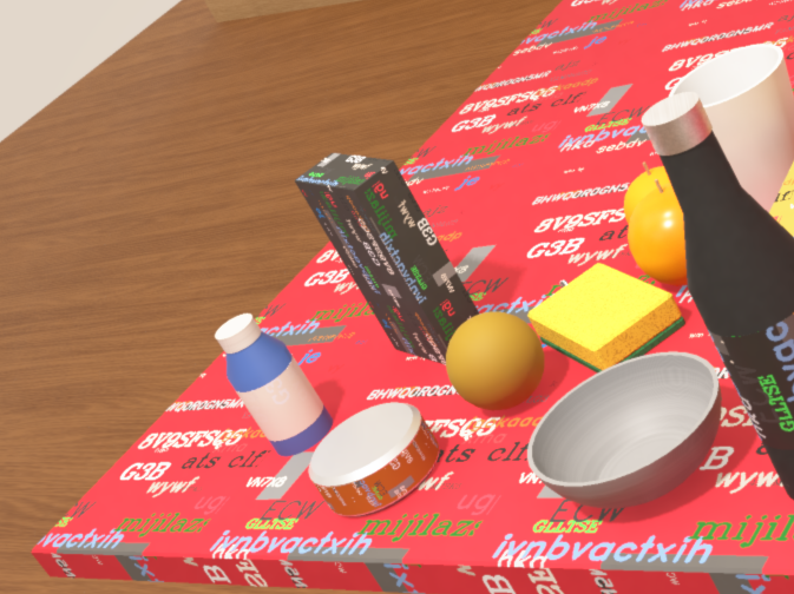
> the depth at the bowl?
Its depth is about 992mm.
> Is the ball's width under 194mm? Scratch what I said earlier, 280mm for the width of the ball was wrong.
Yes.
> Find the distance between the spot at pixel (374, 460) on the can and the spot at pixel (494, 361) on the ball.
Roughly 101mm.
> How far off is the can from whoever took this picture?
About 1050mm.
